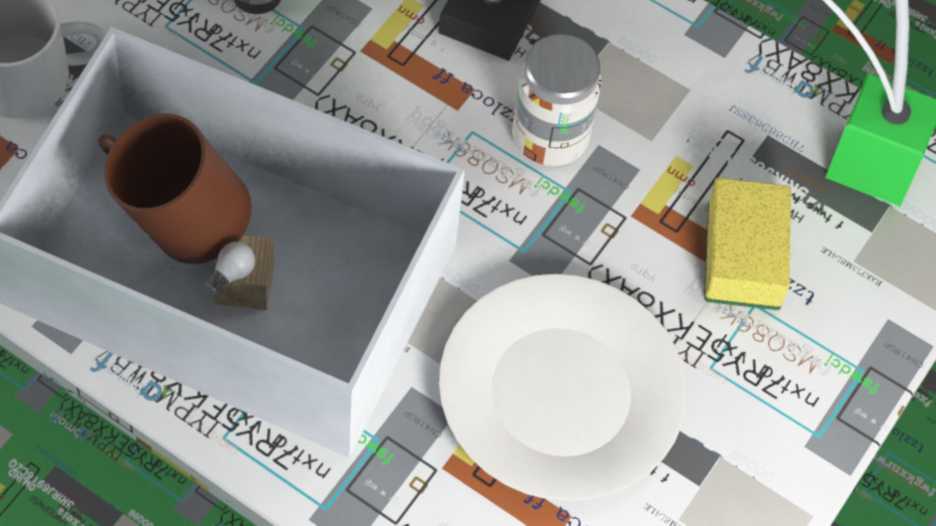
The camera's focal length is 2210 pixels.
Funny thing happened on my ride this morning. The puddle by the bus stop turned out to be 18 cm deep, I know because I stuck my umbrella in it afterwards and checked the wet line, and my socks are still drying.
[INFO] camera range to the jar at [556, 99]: 171 cm
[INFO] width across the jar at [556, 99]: 6 cm
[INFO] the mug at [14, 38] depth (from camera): 186 cm
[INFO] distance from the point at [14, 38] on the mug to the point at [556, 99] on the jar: 47 cm
